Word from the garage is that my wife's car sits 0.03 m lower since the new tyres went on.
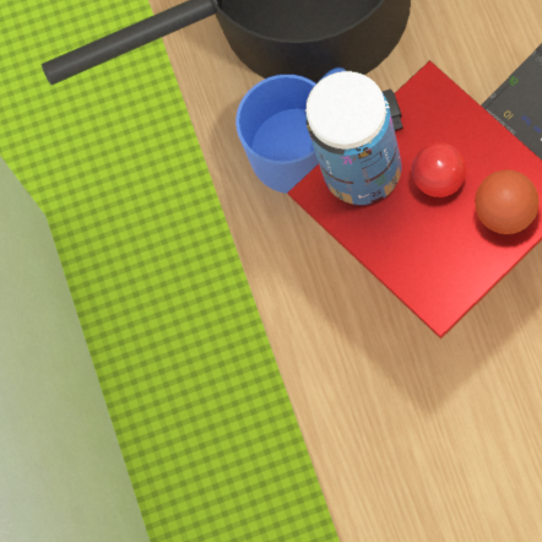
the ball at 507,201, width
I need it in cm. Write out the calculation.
Distance ≈ 166.6 cm
Edge pixels: (484, 224), (529, 179)
Size in the image = √((529 − 484)² + (224 − 179)²) = 64 px
Focal length ≈ 1910 px
Actual size = distance × size in the image ÷ focal length = 166.6 × 64 ÷ 1910 = 5.6 cm
